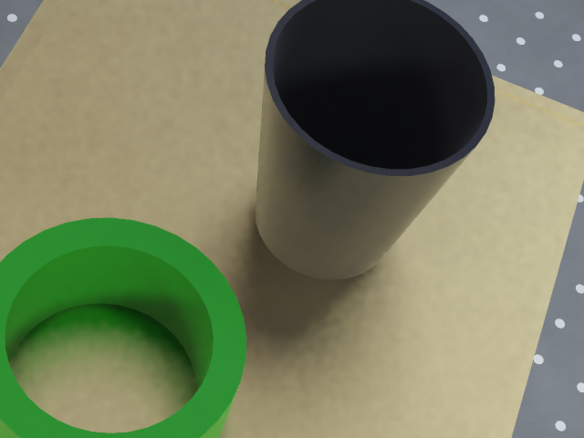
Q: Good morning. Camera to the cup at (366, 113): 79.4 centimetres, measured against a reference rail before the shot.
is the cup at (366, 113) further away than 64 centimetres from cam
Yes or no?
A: Yes.
